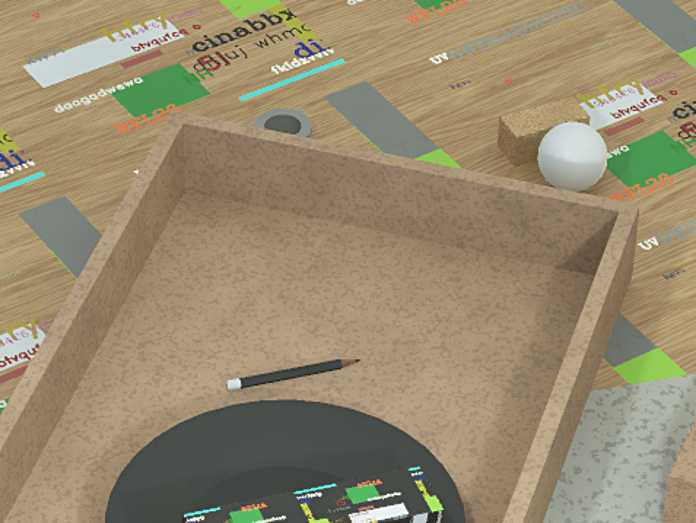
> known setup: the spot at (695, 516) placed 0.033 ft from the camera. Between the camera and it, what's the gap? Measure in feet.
About 7.8 ft, going by the photo. Is 0.033 ft a typo?
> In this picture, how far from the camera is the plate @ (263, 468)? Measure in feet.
8 ft
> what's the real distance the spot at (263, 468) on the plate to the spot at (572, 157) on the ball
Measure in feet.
1.4 ft
